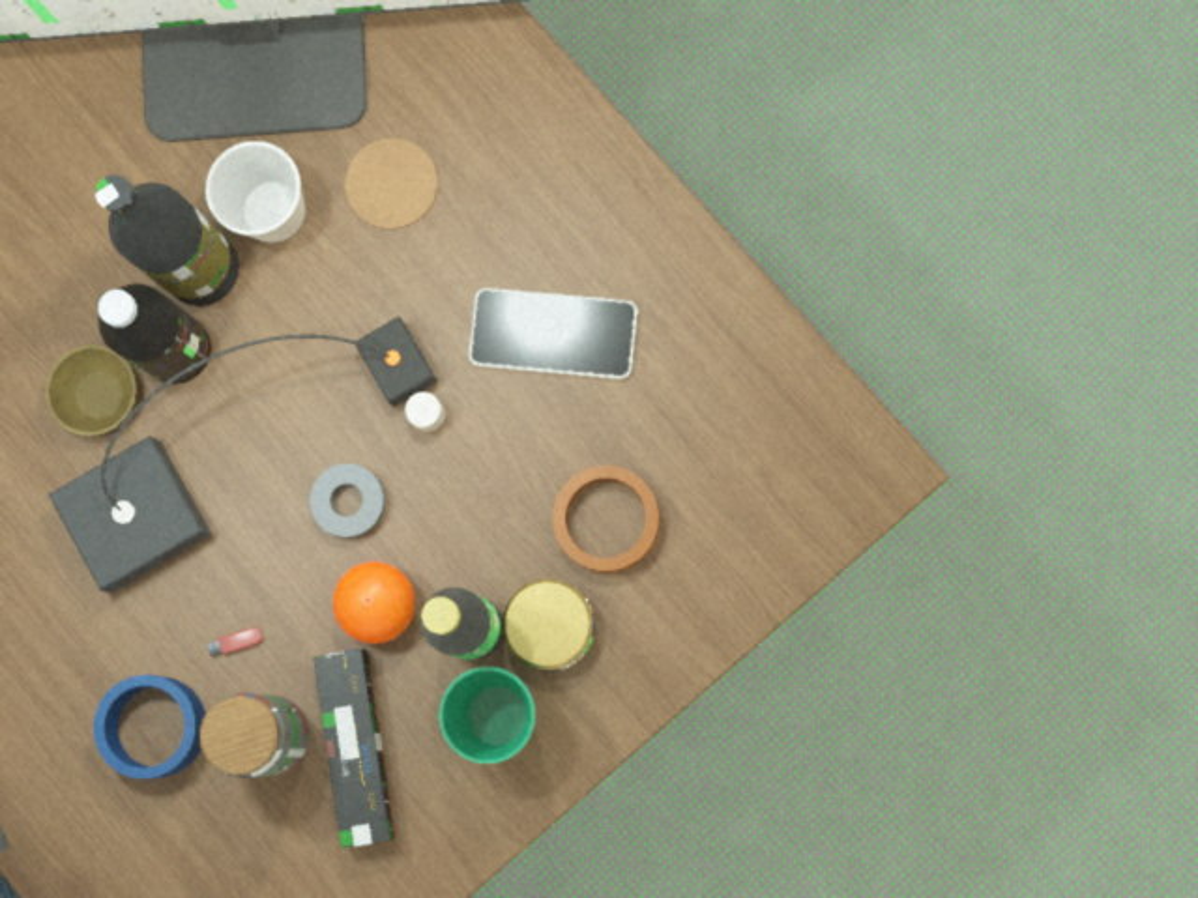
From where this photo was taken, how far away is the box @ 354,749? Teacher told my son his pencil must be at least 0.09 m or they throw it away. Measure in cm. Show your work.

Actual size ≈ 4.9 cm
Edges: (328, 752), (380, 744)
Apparent size = √((380 - 328)² + (752 - 744)²) = 53 px
Focal length ≈ 2180 px
Depth = focal length × actual size / apparent size = 2180 × 4.9 / 53 = 201.5 cm
